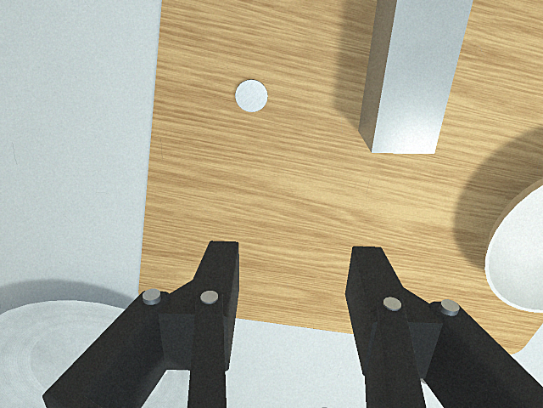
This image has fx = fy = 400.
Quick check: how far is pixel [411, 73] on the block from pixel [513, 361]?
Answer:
201 mm
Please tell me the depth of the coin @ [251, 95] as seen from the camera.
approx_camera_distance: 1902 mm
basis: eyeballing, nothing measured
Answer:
296 mm
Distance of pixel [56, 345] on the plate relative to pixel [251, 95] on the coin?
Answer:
329 mm
